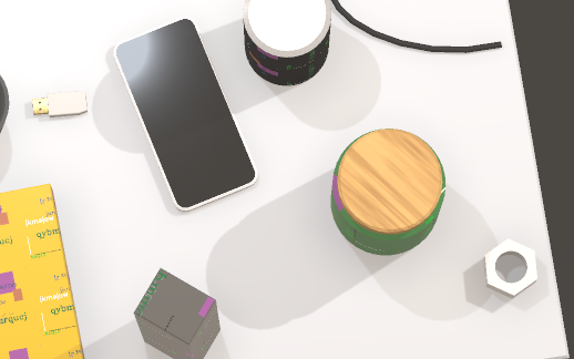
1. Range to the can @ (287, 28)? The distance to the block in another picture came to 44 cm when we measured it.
238 cm, roughly.
